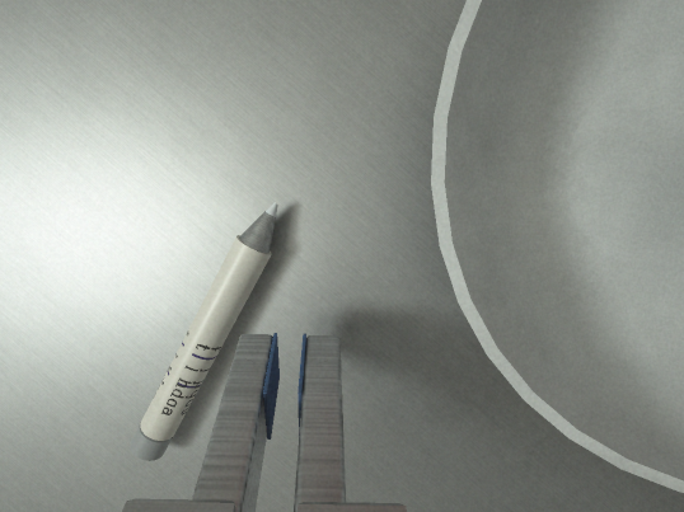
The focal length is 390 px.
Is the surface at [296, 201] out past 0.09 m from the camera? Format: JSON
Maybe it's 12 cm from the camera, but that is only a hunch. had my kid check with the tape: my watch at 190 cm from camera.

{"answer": true}

